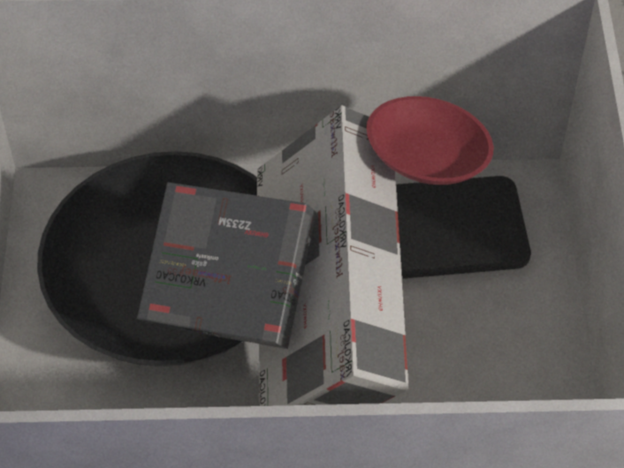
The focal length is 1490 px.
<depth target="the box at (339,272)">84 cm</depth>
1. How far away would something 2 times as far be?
168 cm
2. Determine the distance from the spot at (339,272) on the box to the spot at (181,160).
20 cm
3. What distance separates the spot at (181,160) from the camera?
99 cm
